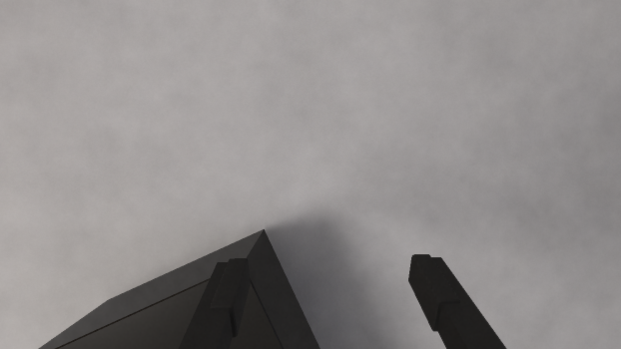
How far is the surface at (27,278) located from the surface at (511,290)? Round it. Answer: 43 cm
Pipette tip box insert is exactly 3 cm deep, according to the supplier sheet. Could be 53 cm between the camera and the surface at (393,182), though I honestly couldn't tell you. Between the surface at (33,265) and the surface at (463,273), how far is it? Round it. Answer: 38 cm
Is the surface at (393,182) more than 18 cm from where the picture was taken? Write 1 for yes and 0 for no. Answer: 1
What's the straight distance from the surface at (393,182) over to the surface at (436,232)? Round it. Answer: 6 cm
